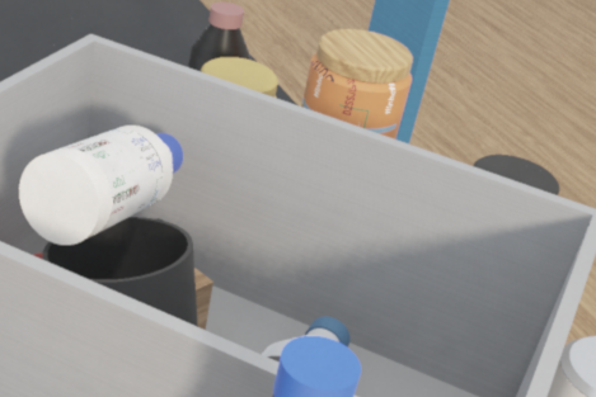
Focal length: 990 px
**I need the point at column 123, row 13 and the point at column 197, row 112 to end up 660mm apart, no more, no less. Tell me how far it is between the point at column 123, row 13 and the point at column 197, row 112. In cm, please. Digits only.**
54.7

